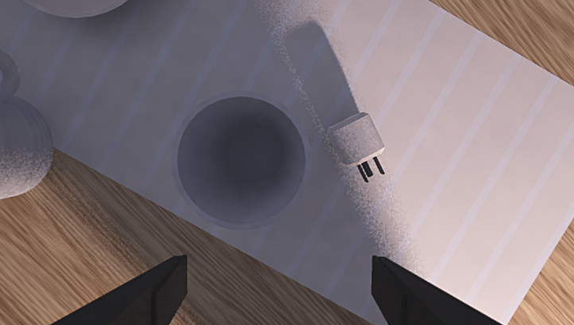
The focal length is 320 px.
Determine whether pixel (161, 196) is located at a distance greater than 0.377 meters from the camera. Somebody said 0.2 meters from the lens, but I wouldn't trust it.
no
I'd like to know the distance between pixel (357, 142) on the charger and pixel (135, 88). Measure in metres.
0.172
